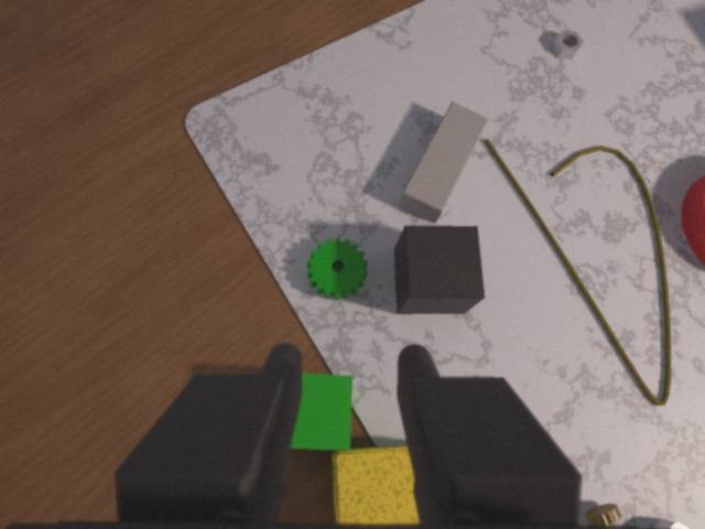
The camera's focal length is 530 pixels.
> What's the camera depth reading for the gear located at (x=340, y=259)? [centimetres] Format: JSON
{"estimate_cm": 34.2}
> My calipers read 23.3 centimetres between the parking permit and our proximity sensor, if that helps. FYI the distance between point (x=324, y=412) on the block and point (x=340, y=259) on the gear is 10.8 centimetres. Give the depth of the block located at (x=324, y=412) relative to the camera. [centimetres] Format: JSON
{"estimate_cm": 30.7}
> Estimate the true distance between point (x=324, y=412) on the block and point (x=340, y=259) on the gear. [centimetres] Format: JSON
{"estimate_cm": 10.8}
